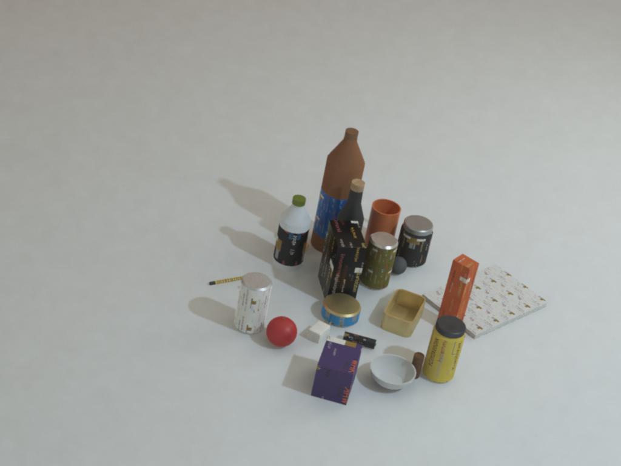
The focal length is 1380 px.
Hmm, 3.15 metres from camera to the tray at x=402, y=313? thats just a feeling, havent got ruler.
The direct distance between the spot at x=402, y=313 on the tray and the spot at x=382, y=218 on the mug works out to 0.25 metres.
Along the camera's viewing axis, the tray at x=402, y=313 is 3.09 metres out.
